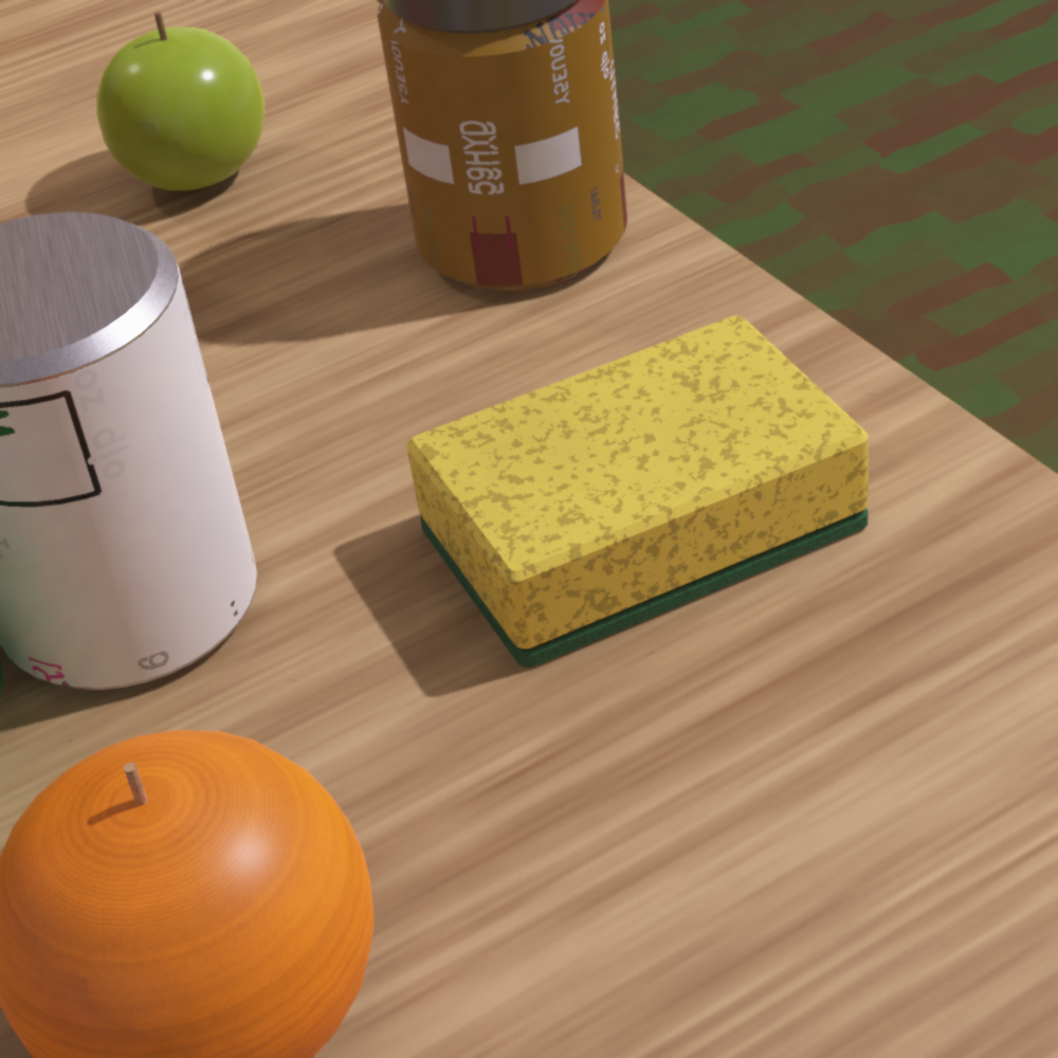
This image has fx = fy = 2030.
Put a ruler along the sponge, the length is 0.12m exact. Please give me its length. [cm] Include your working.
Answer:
Physical span ≈ 12.0 cm, as given
So the length is 12.0 cm.
